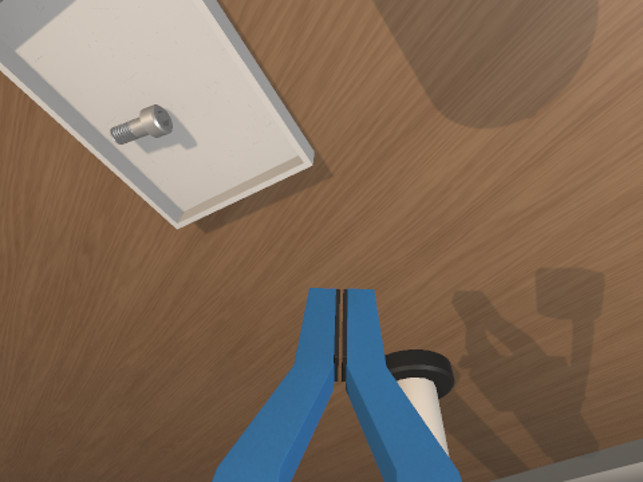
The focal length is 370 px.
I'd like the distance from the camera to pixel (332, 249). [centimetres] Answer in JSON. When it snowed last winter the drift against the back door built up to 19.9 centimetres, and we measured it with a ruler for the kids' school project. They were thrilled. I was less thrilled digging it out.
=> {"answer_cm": 27.7}
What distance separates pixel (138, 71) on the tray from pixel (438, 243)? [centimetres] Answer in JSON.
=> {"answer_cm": 21.3}
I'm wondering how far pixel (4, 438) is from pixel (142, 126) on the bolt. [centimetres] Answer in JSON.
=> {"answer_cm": 61.8}
